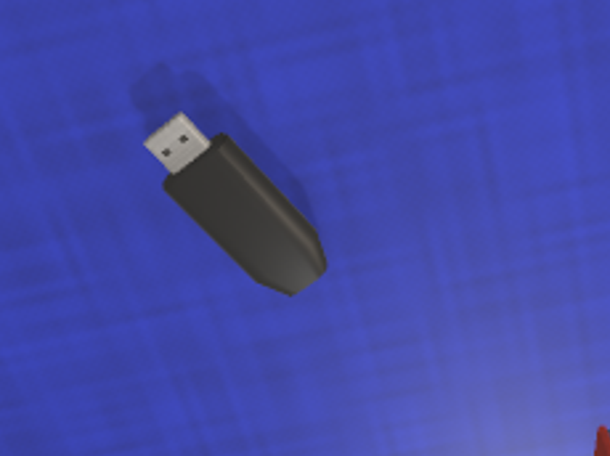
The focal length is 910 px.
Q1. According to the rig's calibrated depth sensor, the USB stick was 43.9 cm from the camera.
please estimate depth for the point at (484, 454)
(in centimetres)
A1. The depth at the point at (484, 454) is 17.9 cm.

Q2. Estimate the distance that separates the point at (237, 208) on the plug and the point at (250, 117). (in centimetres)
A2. The Euclidean distance from the point at (237, 208) on the plug to the point at (250, 117) measures 1.5 cm.

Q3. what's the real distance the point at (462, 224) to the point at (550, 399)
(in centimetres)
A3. The segment joining the point at (462, 224) and the point at (550, 399) has a length of 4.2 cm.

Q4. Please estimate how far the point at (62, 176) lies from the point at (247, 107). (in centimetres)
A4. The vector from the point at (62, 176) to the point at (247, 107) has a length of 3.4 cm.

